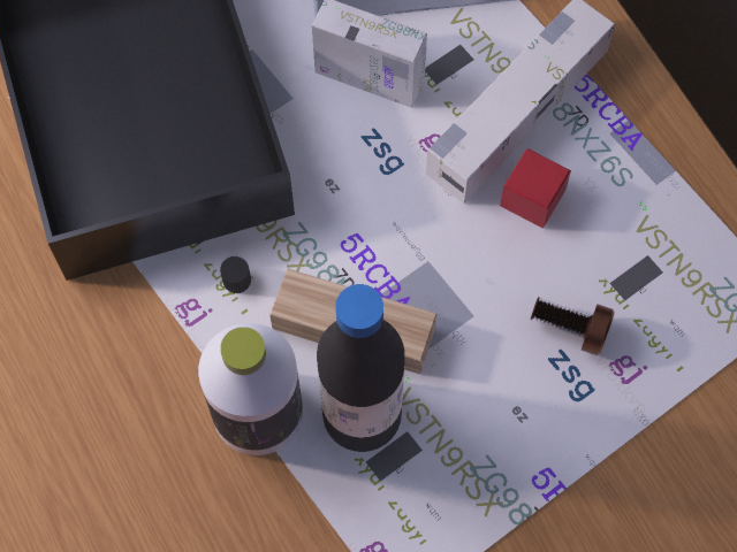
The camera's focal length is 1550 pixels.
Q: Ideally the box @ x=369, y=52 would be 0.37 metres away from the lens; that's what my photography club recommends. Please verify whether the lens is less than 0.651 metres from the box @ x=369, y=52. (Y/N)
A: N
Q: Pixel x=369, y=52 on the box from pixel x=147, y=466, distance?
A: About 0.364 metres.
